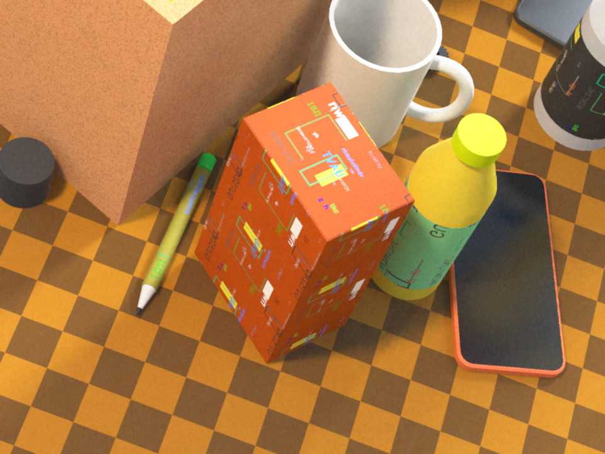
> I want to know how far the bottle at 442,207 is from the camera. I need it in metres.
0.995 m
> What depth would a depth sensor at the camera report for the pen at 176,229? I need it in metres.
1.066 m
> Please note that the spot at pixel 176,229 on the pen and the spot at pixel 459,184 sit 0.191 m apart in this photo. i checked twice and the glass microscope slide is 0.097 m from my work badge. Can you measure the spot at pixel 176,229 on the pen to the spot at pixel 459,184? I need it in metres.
0.191 m
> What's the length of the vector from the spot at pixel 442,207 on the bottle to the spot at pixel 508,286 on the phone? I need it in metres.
0.13 m
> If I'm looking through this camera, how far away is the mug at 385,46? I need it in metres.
1.116 m
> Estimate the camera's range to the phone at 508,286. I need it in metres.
1.073 m
